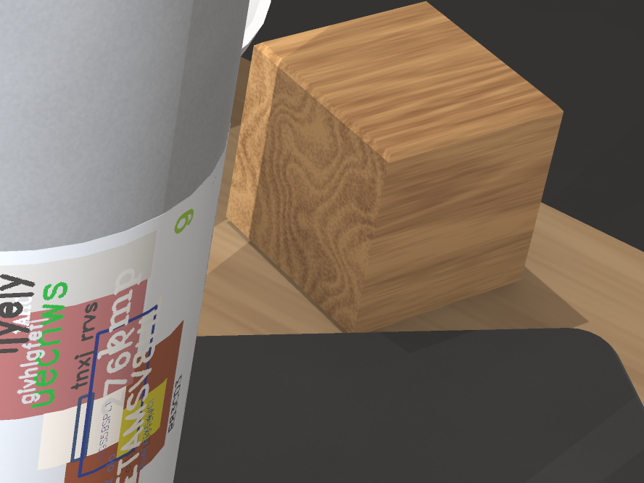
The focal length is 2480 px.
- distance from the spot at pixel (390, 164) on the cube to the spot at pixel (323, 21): 197.4 cm
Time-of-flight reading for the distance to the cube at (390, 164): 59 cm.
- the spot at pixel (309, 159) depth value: 61.6 cm
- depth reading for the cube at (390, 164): 59 cm
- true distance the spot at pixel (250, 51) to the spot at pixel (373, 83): 186.5 cm
